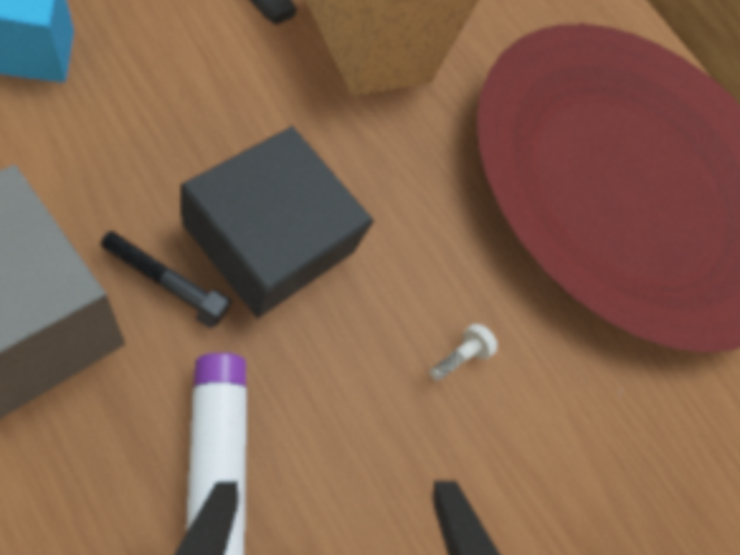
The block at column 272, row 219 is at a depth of 18.4 cm.
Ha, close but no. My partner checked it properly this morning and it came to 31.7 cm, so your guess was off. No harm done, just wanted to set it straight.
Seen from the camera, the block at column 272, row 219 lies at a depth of 31.7 cm.
